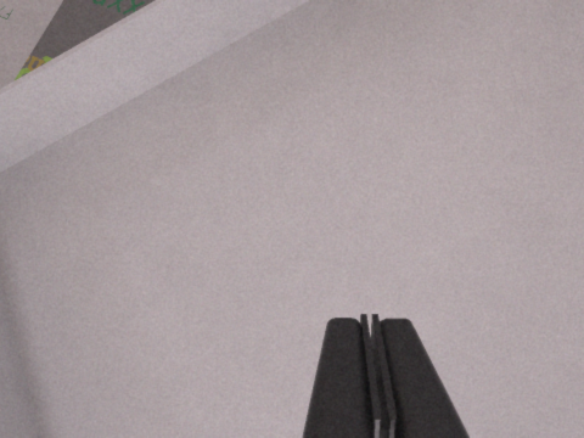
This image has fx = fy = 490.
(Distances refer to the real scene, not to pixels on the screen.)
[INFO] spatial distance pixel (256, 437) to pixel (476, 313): 0.094m
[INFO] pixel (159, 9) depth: 0.196m
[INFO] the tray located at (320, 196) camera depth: 0.201m
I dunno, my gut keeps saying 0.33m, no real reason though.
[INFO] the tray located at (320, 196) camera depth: 0.201m
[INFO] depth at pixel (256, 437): 0.186m
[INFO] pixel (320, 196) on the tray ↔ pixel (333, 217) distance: 0.01m
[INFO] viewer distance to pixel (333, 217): 0.198m
